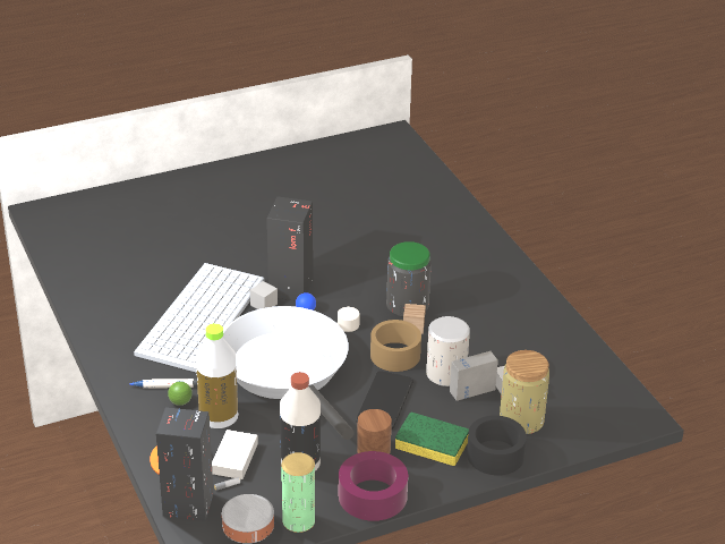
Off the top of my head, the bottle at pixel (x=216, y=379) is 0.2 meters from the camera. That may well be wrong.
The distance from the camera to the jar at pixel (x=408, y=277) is 2.92 meters.
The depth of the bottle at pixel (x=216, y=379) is 2.65 meters.
